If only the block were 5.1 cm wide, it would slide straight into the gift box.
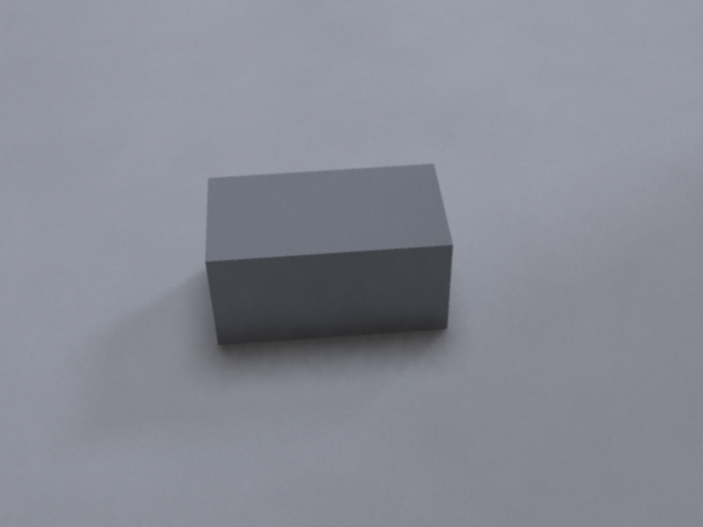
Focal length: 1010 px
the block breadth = 5.9 cm.
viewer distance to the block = 24.2 cm.
